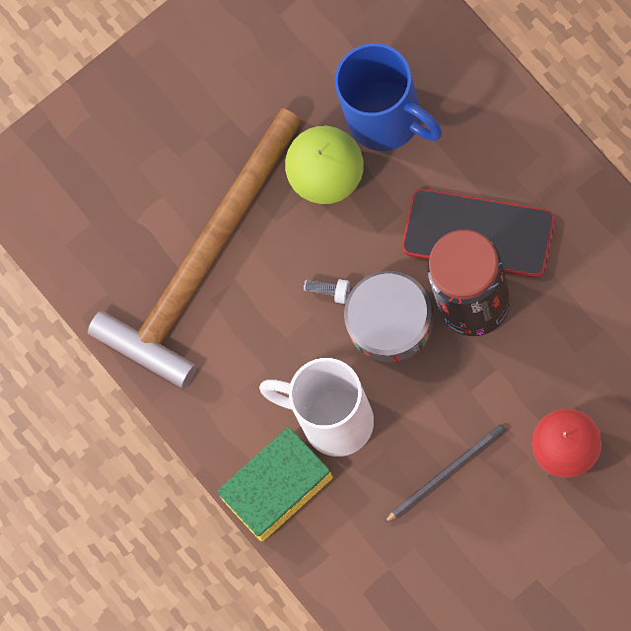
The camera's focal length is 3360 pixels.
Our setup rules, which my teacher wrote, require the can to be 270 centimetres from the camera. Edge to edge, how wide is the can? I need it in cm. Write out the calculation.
Depth ≈ 324.4 cm
Endpoints: (347, 330), (430, 302)
Apparent span = √((430 − 347)² + (330 − 302)²) = 88 px
Physical span = depth × apparent span / focal length = 324.4 × 88 / 3360 = 8.5 cm
